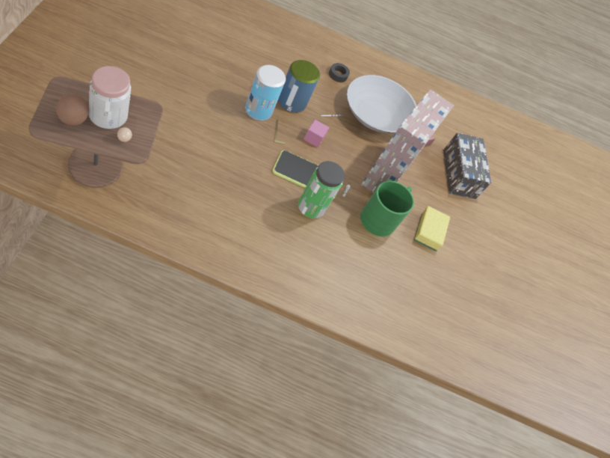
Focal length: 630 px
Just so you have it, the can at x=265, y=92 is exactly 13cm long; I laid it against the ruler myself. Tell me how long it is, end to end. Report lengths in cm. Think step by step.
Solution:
Actual span = 13.0 cm, as given
So the length is 13.0 cm.
